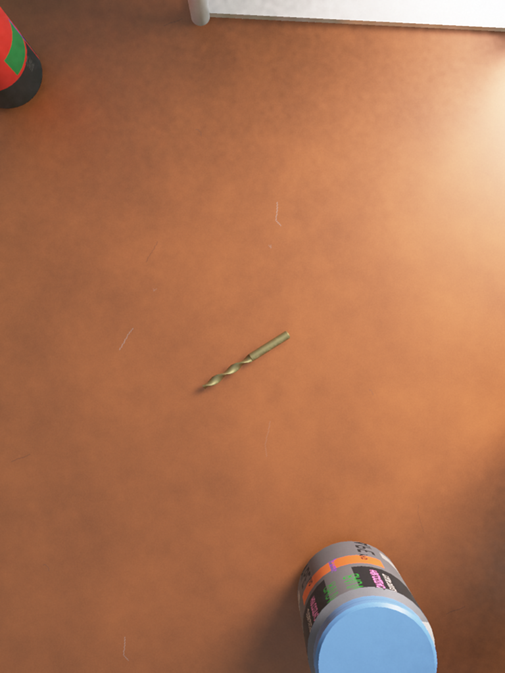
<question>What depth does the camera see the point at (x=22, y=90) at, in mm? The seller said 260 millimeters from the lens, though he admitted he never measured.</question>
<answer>Roughly 554 millimeters from the viewpoint.</answer>
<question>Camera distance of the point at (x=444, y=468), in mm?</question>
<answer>About 582 millimeters from the camera.</answer>
